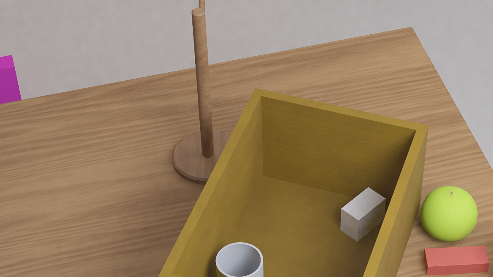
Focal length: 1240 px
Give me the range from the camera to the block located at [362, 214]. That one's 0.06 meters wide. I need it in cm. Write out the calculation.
Physical size ≈ 6.0 cm (from the question)
Edges: (351, 200), (374, 227)
Size in the image = sqrt((374 - 351)^2 + (227 - 200)^2) = 35 px
Depth = focal length * physical size / size in the image = 1240 * 6.0 / 35 = 212.6 cm
